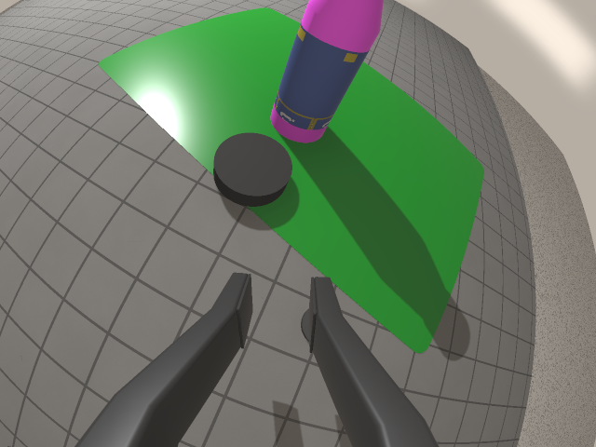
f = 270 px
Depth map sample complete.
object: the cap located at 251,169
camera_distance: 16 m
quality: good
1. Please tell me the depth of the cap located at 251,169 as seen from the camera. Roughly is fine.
It looks closer to 16 cm, so I'd double-check that 16 m.
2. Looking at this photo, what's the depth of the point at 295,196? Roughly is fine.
18 cm
